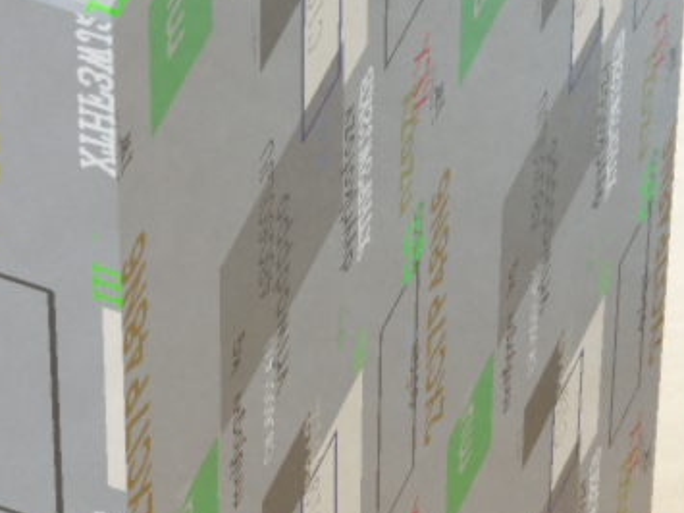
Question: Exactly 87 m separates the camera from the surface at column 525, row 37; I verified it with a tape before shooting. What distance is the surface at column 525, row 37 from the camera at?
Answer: I think there's been a mix-up: it looks like 87 cm, not 87 m.

